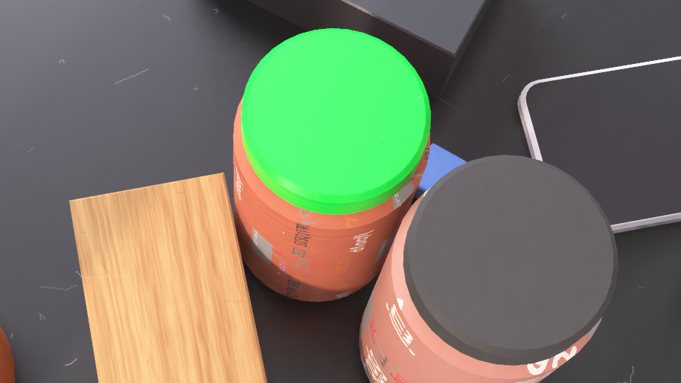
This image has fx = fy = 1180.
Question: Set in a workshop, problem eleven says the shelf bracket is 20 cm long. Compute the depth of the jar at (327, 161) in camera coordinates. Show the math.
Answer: Physical span ≈ 6.3 cm
Opposite edges: (234, 165), (426, 165)
Apparent span = 426 - 234 = 192 px
Depth = focal length × physical span / apparent span = 1180 × 6.3 / 192 = 38.7 cm
